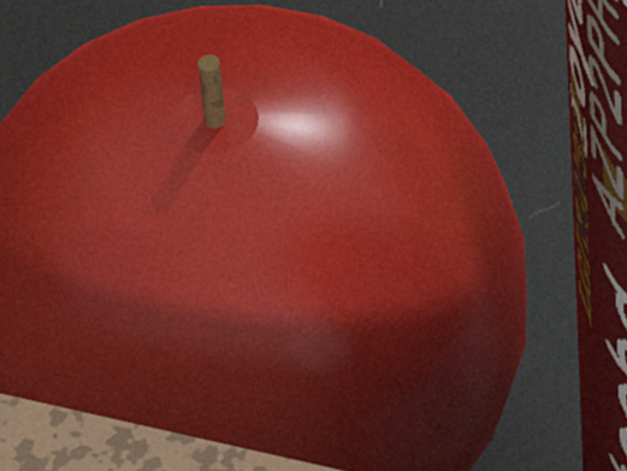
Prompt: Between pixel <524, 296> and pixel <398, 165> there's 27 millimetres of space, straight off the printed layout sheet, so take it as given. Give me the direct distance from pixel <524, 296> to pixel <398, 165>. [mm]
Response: 27 millimetres

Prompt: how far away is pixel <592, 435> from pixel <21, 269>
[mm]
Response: 75 millimetres

